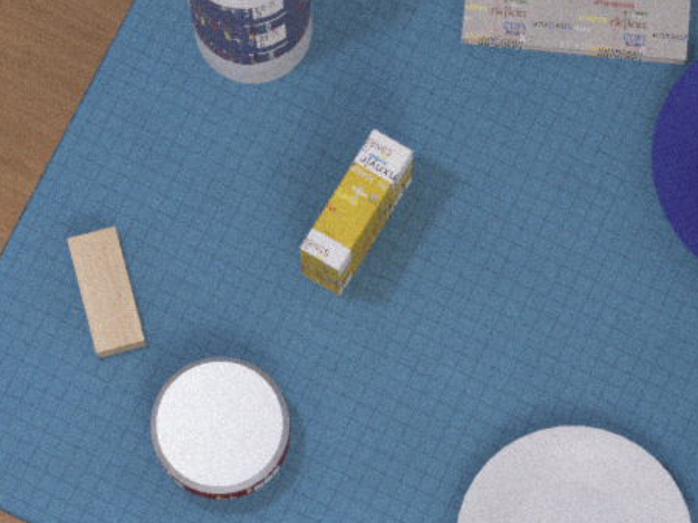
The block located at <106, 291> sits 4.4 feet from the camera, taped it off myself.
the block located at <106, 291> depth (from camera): 4.4 feet
